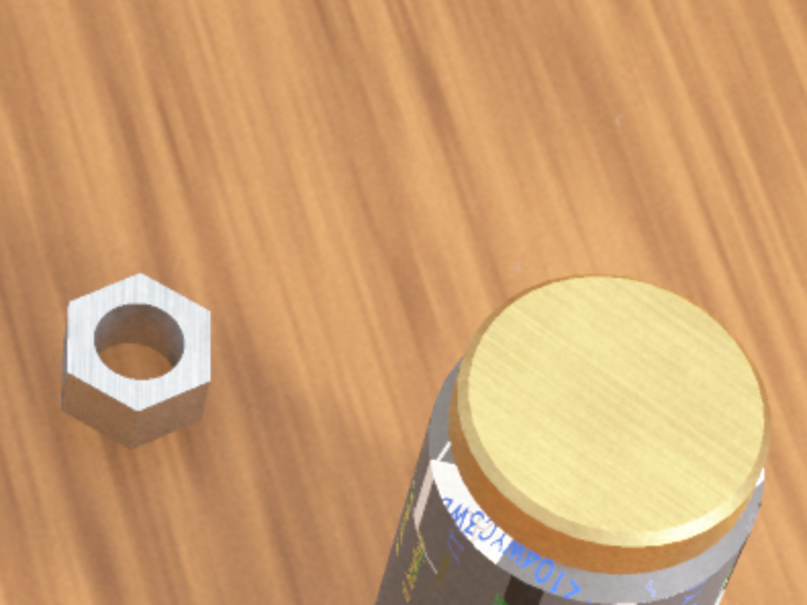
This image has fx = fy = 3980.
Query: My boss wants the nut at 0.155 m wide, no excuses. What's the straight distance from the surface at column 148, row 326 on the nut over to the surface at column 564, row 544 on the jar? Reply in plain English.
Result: Measured point to point, the surface at column 148, row 326 on the nut and the surface at column 564, row 544 on the jar are 0.172 m apart.
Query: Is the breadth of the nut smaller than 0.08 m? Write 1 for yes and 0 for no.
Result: 1
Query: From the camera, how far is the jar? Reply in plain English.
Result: The range from the camera to the jar is 0.769 m.
